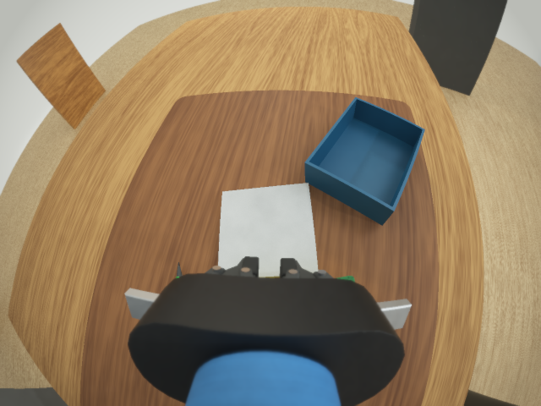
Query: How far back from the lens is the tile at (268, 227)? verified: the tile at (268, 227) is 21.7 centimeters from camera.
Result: 21.7 centimeters
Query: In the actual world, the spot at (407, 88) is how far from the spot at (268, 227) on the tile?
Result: 33.2 centimeters
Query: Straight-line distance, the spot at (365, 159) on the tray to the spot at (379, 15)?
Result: 64.5 centimeters
